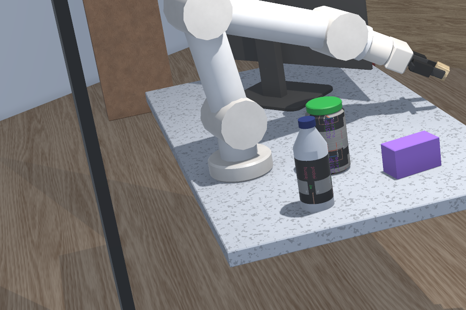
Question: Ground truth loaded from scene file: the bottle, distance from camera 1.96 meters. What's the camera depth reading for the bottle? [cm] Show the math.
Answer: Distance: about 196.0 cm (your figure)
There's nothing to calculate: the depth is 196.0 cm.
